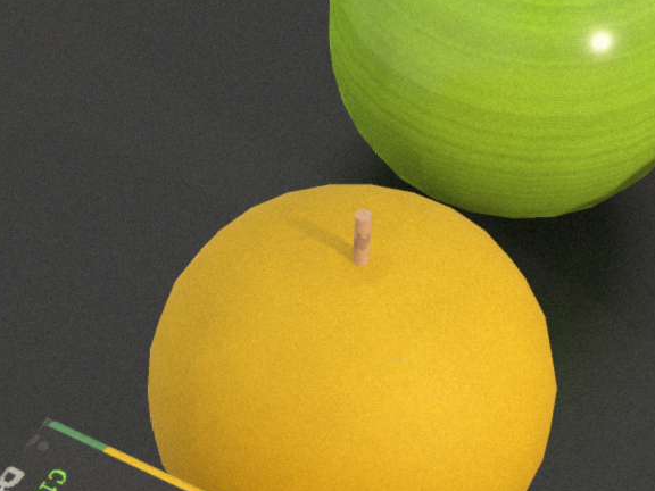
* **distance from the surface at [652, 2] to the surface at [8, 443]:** 14.5 cm
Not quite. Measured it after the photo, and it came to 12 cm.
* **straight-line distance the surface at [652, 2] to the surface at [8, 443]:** 12 cm
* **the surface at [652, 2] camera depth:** 22.7 cm
